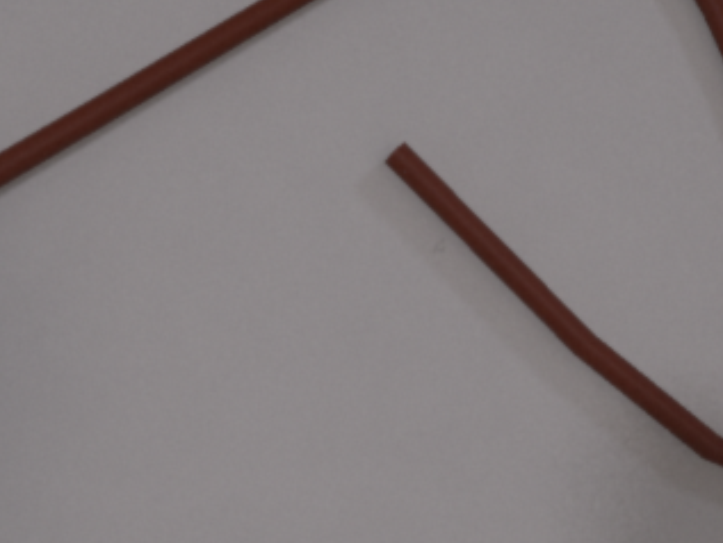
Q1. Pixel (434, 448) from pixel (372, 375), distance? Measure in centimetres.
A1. 1.5 cm.

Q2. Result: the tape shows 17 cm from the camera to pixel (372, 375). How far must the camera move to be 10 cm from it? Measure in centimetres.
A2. 7 cm.

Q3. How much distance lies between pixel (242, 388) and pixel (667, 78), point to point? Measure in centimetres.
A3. 8.5 cm.

